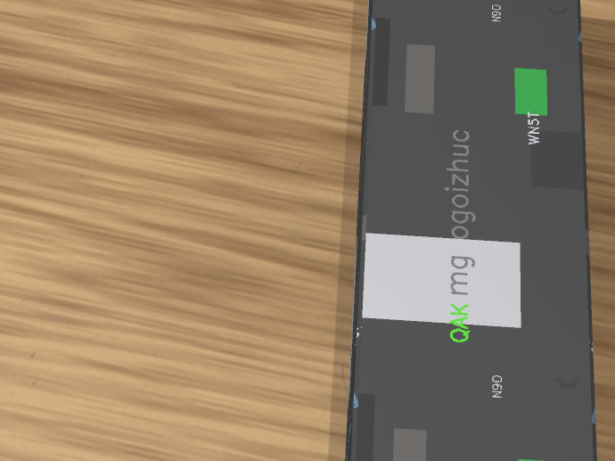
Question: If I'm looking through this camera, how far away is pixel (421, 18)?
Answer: Pixel (421, 18) is at a depth of 34.4 cm.

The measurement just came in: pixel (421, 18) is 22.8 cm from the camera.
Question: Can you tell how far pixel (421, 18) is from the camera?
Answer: The camera sees pixel (421, 18) at a depth of 22.8 cm.

